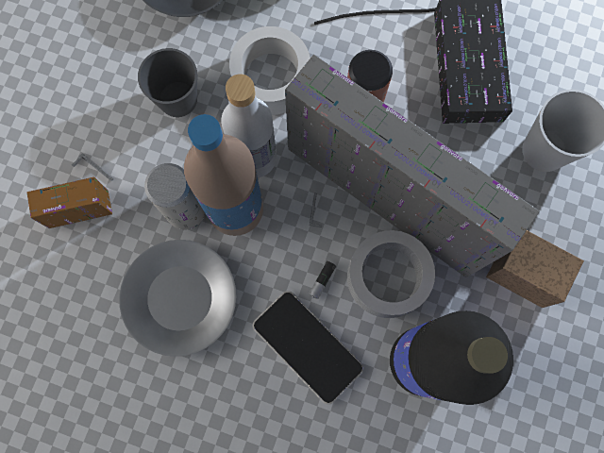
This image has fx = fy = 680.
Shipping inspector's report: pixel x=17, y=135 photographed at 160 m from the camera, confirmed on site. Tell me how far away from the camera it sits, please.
It looks closer to 0.934 m, so I'd double-check that 160 m.
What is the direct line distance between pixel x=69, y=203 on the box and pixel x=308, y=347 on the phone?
roughly 0.352 m
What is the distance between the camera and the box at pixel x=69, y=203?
roughly 0.846 m
